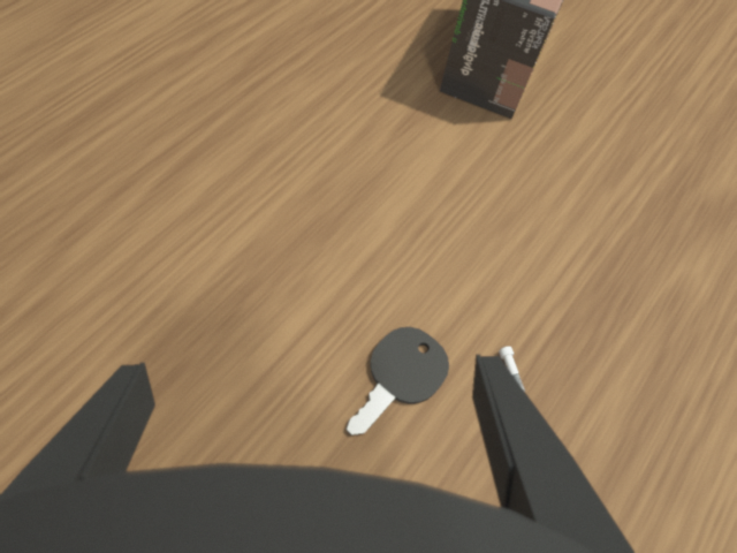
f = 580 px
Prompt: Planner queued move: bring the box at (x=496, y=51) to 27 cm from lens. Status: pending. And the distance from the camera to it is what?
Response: 23.8 cm

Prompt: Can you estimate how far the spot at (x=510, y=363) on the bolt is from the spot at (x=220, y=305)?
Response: 10.5 cm

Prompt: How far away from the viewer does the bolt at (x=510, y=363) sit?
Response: 20.4 cm

